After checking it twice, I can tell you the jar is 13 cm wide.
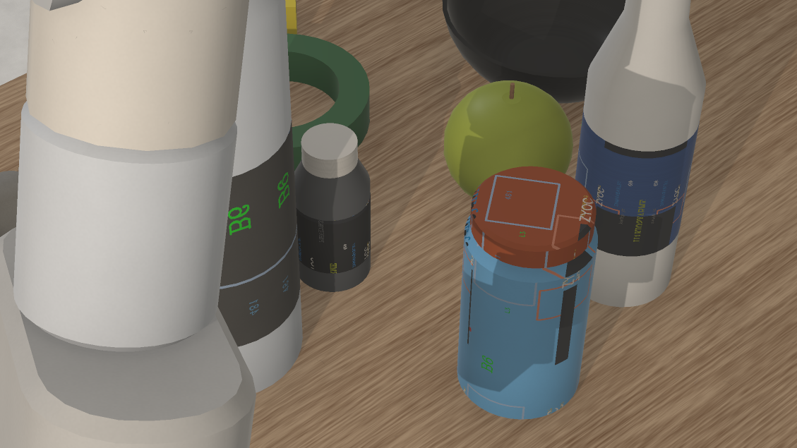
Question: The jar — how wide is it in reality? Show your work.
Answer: Real size ≈ 13.0 cm, as given
Answer: 13.0 cm
